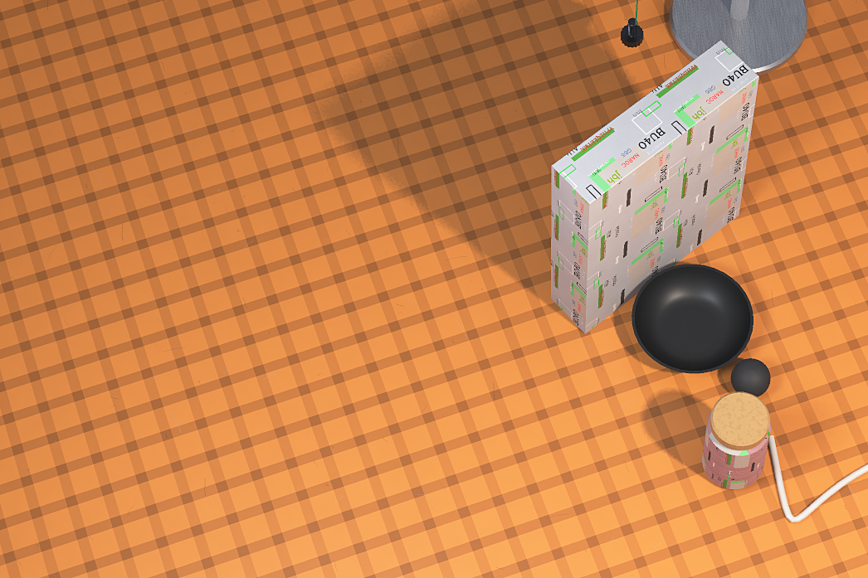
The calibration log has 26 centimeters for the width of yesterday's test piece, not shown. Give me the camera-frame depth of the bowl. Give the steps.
True size ≈ 12.2 cm
Edges: (631, 318), (753, 318)
Size in pixels = 753 − 631 = 122 px
Focal length ≈ 2480 px
Distance = focal length × true size ÷ size in pixels = 2480 × 12.2 ÷ 122 = 248.0 cm
